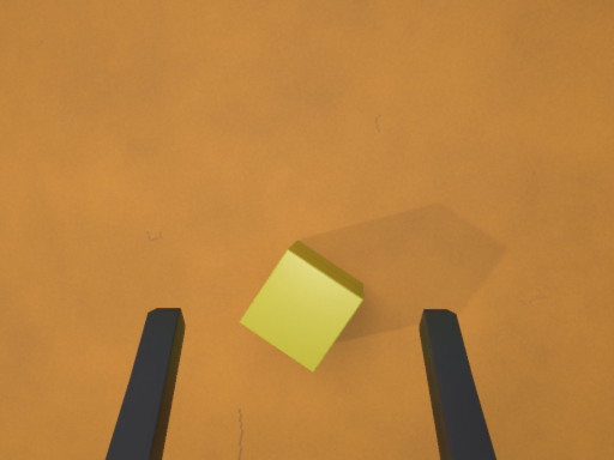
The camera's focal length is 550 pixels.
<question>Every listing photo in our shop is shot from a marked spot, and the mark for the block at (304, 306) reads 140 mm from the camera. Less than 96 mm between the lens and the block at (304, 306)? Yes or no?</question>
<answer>no</answer>
